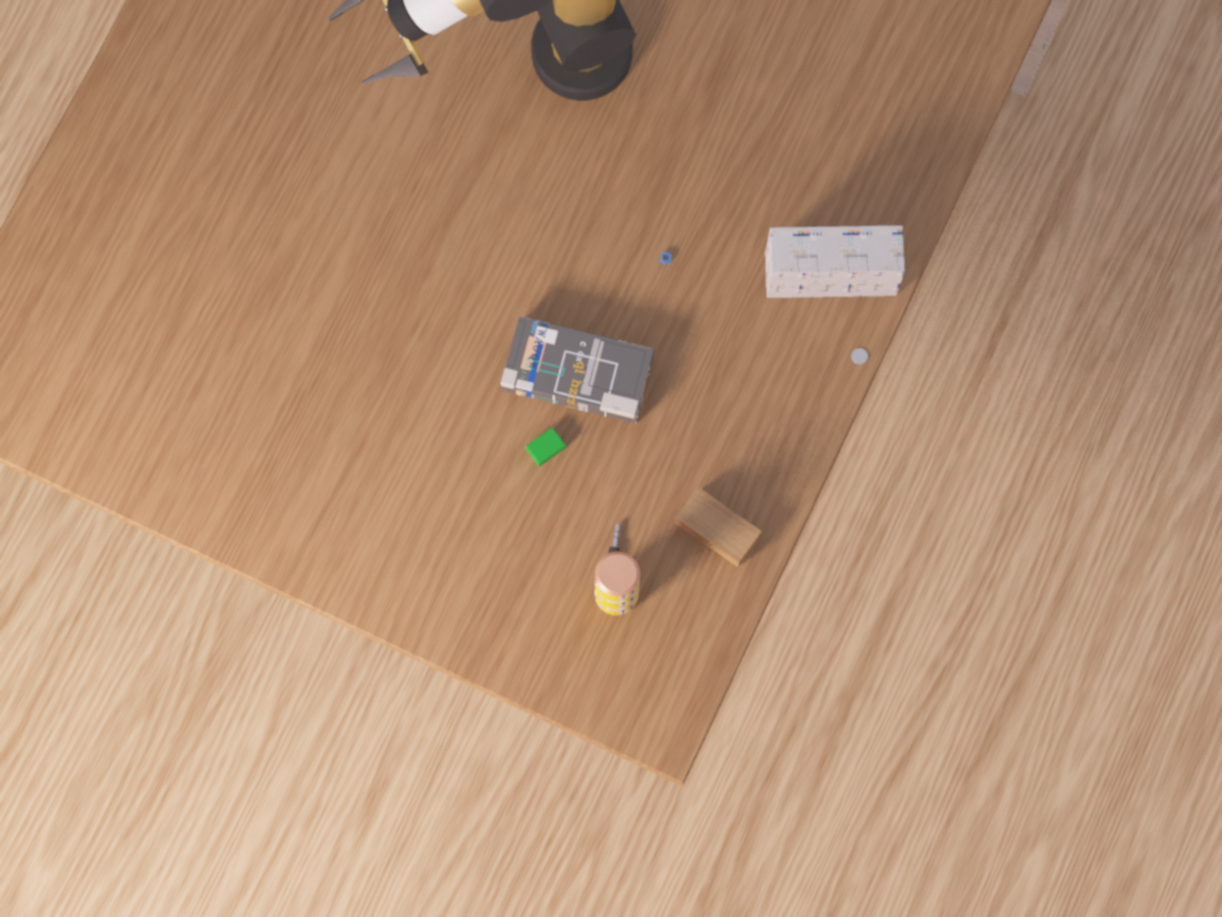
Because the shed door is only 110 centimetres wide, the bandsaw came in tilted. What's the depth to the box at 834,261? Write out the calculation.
True size ≈ 16.8 cm
Endpoints: (766, 262), (903, 260)
Apparent size = √((903 − 766)² + (262 − 260)²) = 137 px
Focal length ≈ 2820 px
Depth = focal length × true size / apparent size = 2820 × 16.8 / 137 = 345.8 cm
